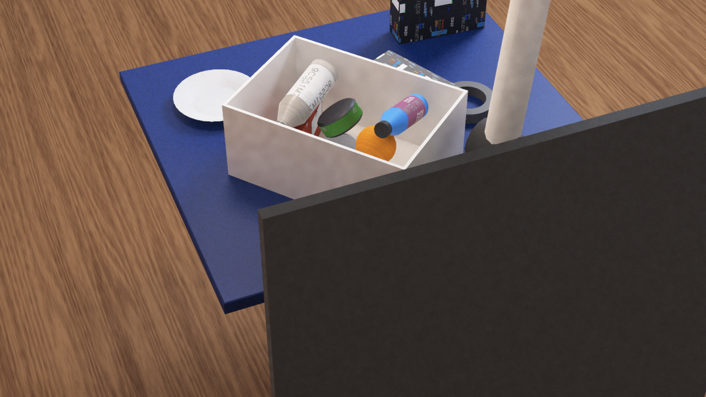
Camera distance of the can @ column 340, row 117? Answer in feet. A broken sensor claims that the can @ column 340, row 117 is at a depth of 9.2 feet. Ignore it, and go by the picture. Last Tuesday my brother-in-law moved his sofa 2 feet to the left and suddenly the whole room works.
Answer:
7.1 feet
